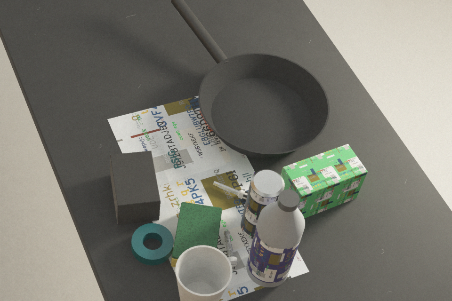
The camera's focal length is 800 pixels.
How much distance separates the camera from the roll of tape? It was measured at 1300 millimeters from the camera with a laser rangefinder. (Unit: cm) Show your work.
Depth = 130.0 cm (your figure)
Answer: 130.0 cm
